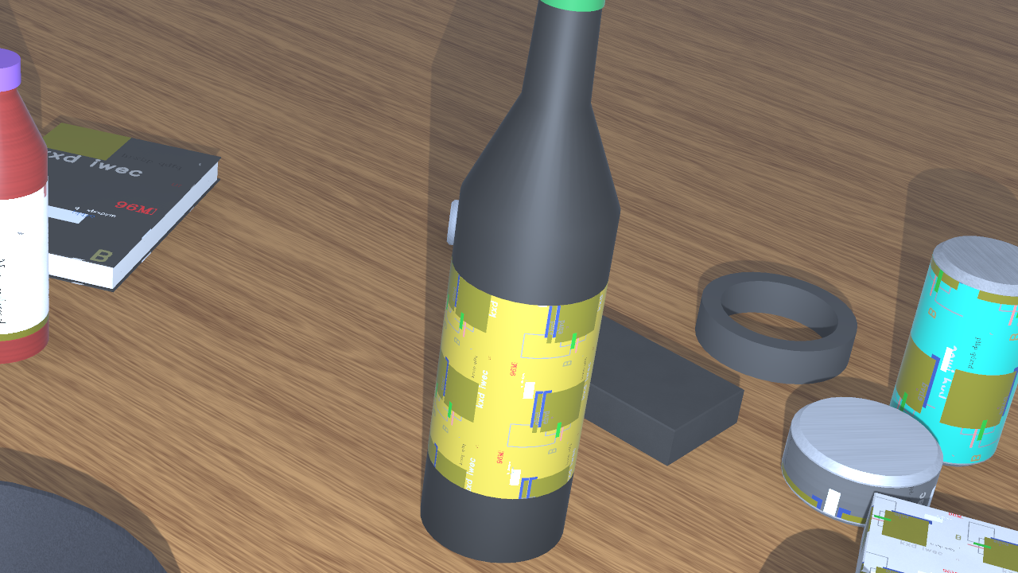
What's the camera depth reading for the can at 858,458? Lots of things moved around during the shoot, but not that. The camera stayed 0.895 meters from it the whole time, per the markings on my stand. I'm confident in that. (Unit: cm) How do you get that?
Depth ≈ 89.5 cm (from the question)
There's nothing to calculate: the depth is 89.5 cm.
